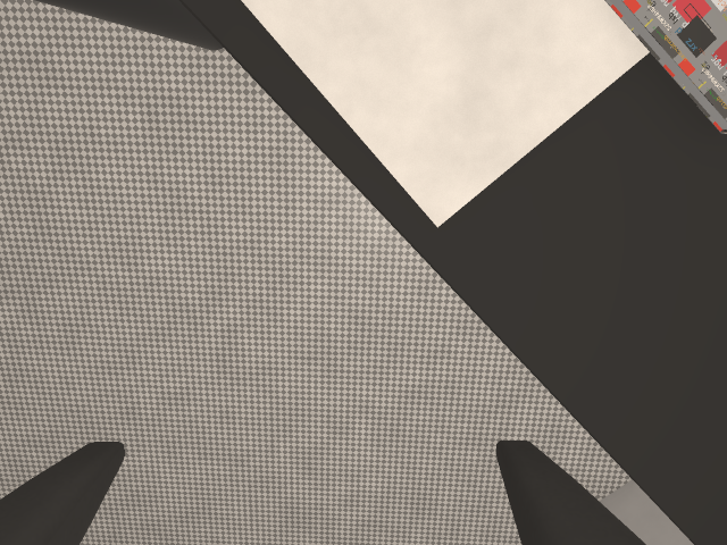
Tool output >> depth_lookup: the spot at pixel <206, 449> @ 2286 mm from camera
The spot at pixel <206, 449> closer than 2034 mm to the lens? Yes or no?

No

